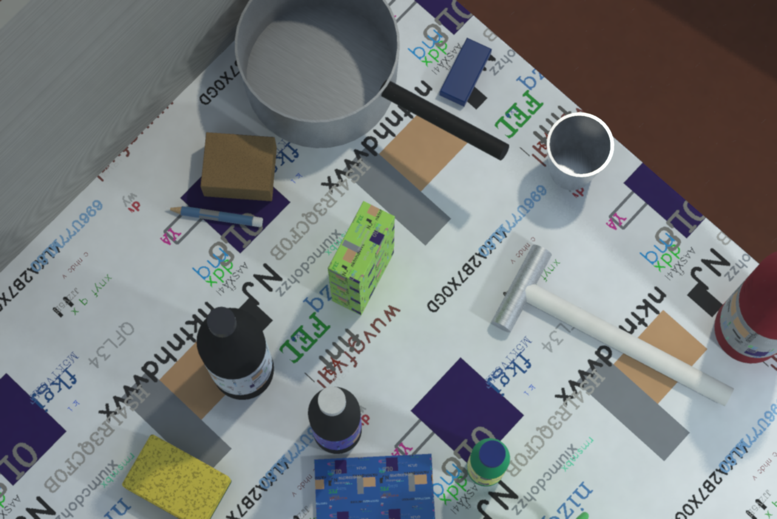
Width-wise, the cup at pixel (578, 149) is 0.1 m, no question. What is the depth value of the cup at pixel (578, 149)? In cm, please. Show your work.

Physical size: about 10.0 cm (as stated)
Edge pixels: (550, 174), (602, 122)
Apparent size = sqrt((602 - 550)^2 + (174 - 122)^2) = 74 px
Focal length: about 1770 px
Depth = focal length * physical size / apparent size = 1770 * 10.0 / 74 = 239.2 cm
